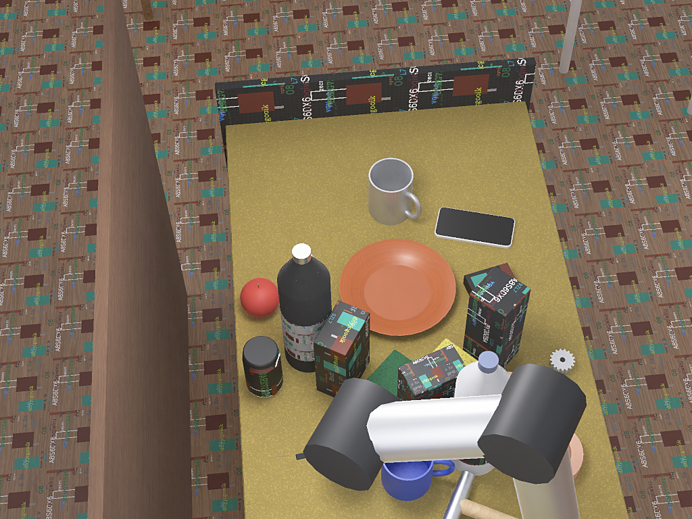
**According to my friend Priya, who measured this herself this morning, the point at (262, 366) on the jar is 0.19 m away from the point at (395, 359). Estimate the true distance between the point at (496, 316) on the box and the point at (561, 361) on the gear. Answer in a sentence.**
It comes to 0.17 m.

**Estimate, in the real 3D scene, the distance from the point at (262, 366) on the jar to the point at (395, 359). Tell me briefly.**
Using the given value, 0.19 m.

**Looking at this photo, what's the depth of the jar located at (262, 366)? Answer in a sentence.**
The depth is 1.52 m.

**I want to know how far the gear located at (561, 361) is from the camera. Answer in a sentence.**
That's 1.61 m.

